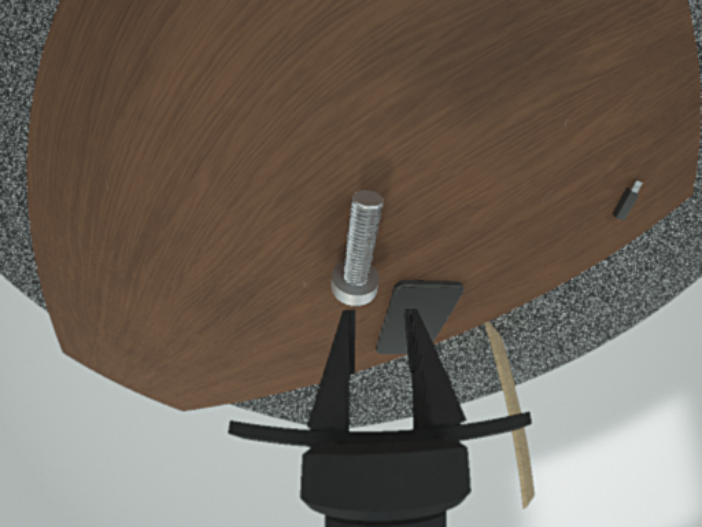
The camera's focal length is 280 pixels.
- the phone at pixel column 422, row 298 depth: 261 millimetres.
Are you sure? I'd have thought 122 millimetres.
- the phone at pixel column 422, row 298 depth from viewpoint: 261 millimetres.
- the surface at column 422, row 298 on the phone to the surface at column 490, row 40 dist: 220 millimetres.
